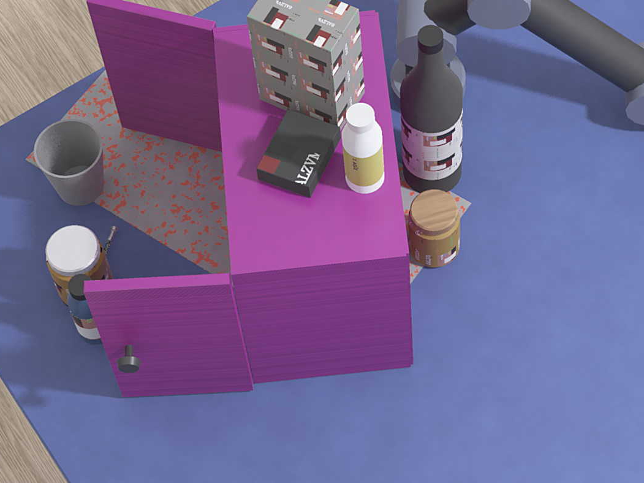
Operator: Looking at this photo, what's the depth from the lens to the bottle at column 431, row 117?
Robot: 2.22m
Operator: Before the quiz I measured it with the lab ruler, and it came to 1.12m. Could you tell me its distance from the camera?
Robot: 1.12m
